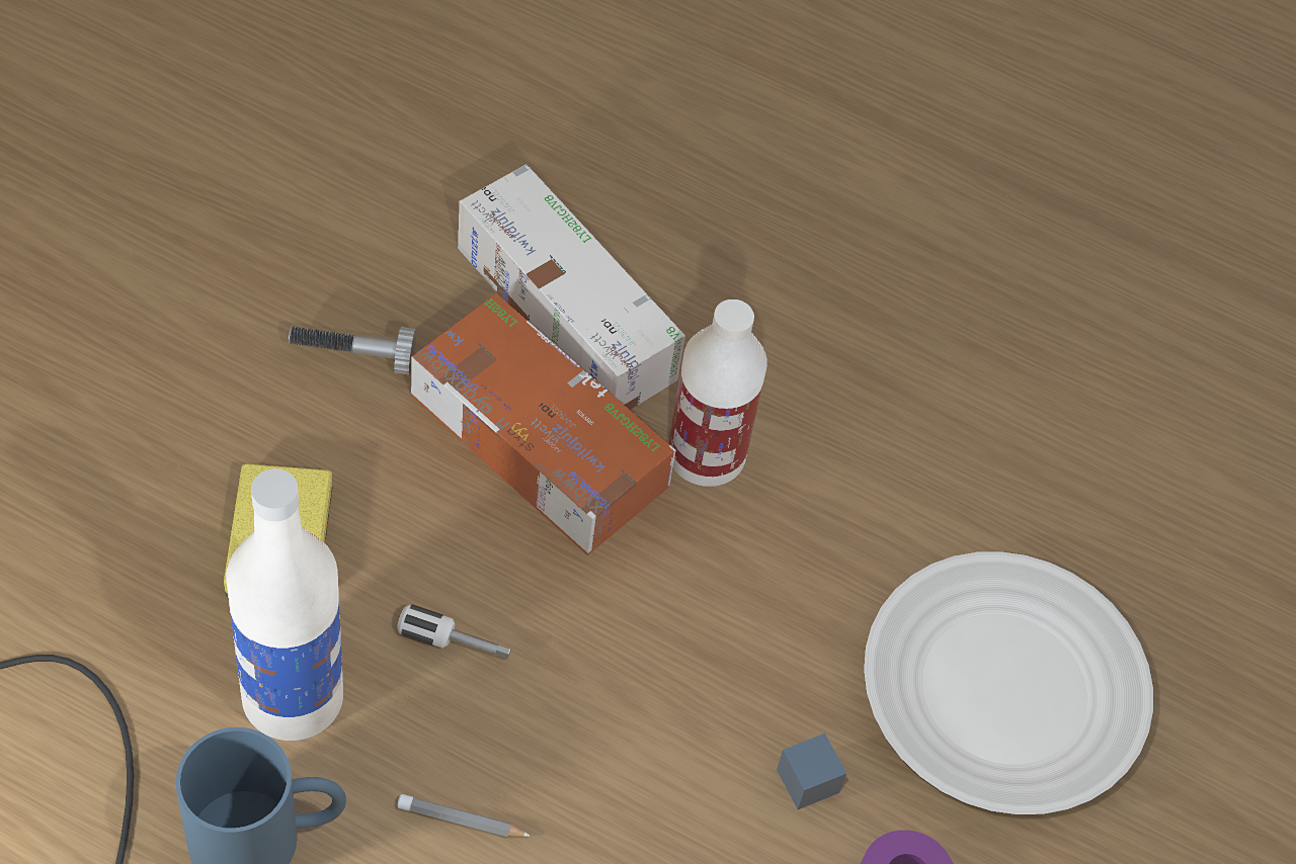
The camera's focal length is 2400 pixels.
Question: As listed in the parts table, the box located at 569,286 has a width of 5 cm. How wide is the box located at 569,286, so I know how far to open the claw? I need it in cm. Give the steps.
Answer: True span ~ 5.0 cm (as stated)
There's nothing to calculate: the width is 5.0 cm.
